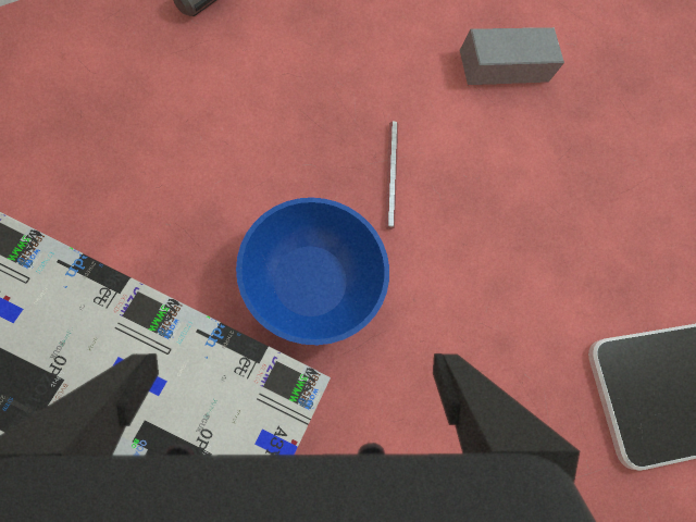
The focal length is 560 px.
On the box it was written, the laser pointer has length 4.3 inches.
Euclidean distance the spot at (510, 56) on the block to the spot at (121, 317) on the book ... 11.6 inches
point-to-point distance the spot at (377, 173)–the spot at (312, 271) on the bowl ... 3.2 inches
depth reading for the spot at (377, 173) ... 14.3 inches
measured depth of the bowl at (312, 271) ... 13.1 inches
